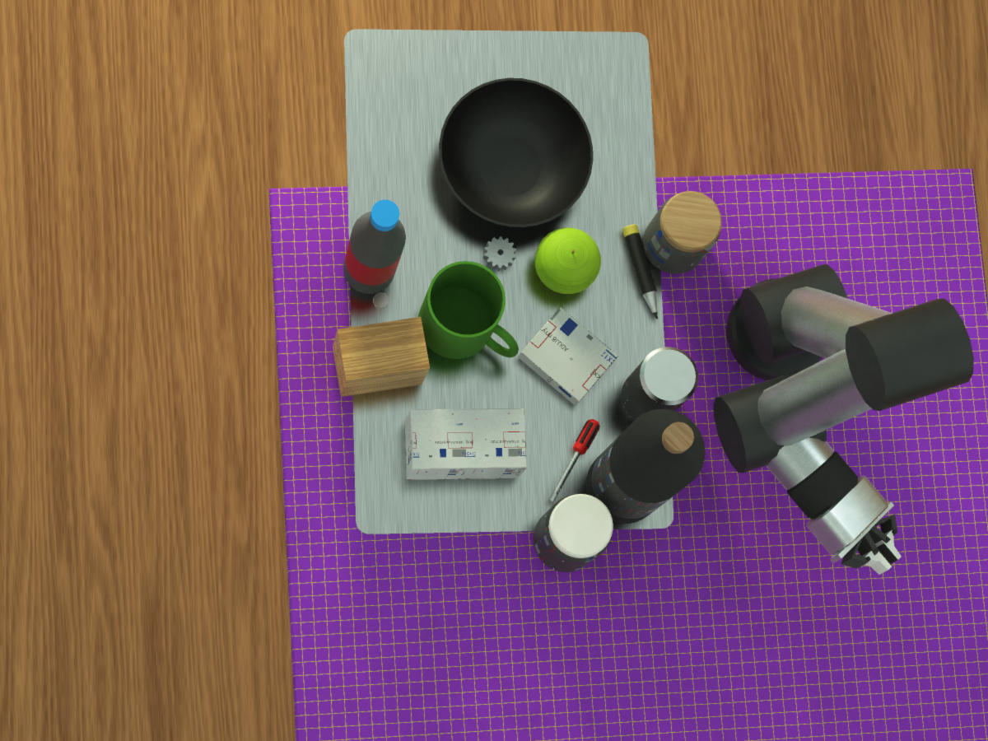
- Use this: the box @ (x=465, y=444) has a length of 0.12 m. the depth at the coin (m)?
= 2.37
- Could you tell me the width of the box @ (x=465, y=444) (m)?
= 0.07
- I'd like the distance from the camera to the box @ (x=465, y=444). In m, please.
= 2.28
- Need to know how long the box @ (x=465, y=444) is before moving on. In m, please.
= 0.12
